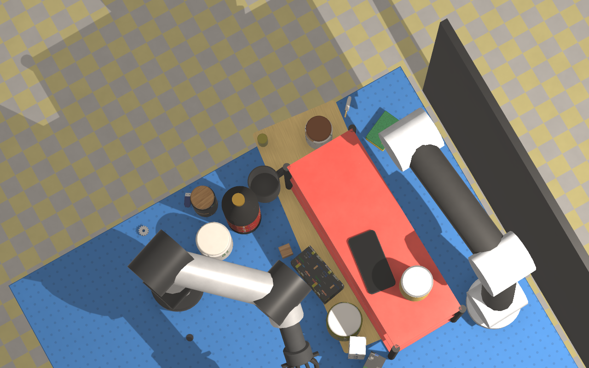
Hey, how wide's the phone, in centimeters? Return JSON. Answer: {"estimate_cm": 7}
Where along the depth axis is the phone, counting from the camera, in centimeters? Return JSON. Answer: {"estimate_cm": 429}
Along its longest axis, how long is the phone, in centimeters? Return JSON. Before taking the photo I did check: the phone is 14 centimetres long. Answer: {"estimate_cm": 14}
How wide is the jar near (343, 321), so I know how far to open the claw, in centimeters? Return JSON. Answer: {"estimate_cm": 9}
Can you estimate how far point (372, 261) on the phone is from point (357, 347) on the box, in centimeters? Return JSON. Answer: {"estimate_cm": 22}
